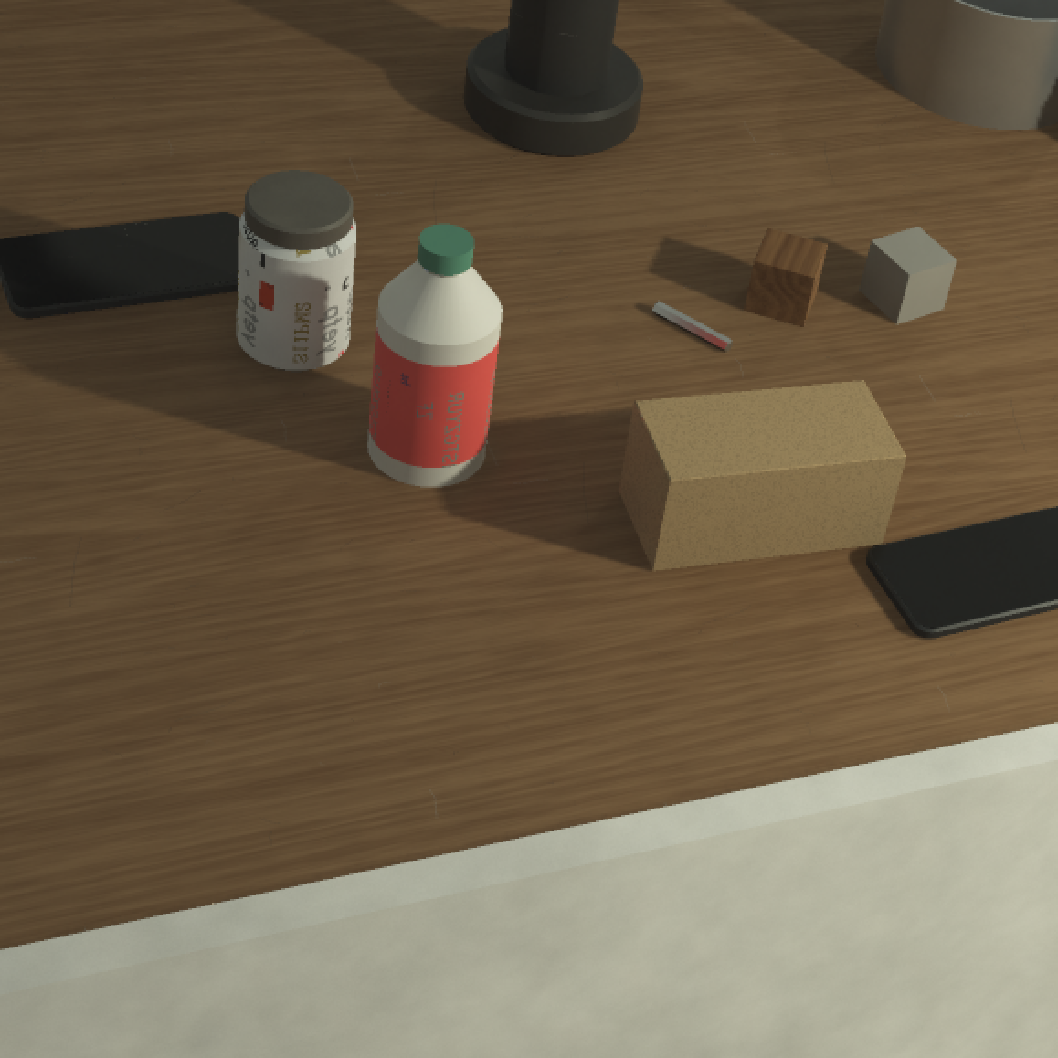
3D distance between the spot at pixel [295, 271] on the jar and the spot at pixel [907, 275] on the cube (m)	0.4
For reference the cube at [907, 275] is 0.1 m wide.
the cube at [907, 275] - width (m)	0.1
